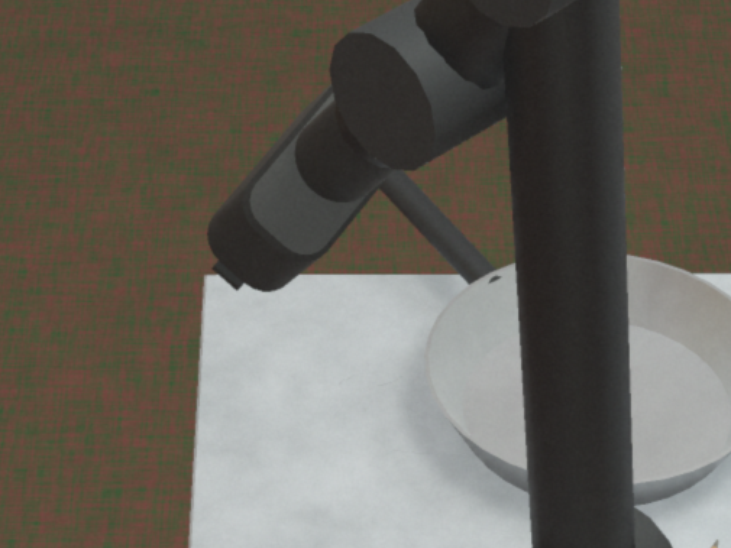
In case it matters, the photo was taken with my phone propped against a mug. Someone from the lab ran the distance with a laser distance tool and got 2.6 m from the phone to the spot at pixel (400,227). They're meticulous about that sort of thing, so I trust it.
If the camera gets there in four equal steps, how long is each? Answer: 0.65 m
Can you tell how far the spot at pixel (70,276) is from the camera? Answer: Approx. 2.54 m
